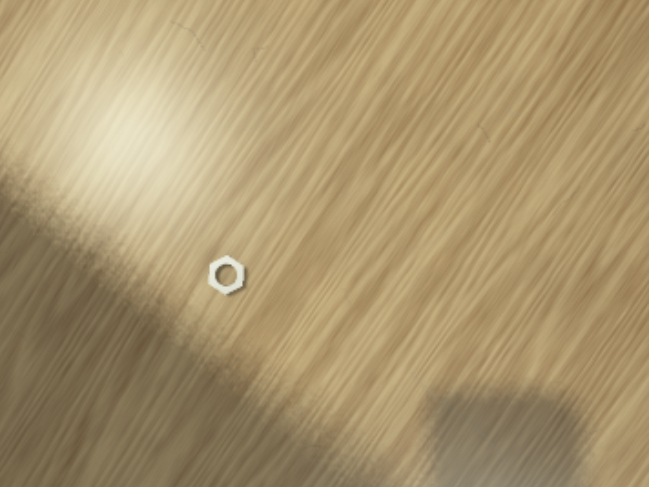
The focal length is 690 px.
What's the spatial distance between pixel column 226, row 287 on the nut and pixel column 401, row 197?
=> About 9.4 centimeters.
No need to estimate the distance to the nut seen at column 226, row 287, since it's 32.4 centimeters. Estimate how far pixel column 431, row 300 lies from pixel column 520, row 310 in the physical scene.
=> About 4.4 centimeters.
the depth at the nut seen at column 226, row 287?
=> 32.4 centimeters.
